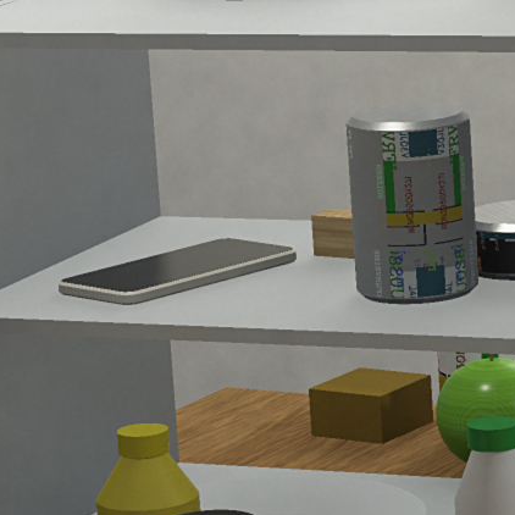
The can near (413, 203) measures 7 centimeters across.
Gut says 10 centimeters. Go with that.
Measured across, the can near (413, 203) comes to 7 centimeters.
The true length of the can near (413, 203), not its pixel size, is 12 centimeters.
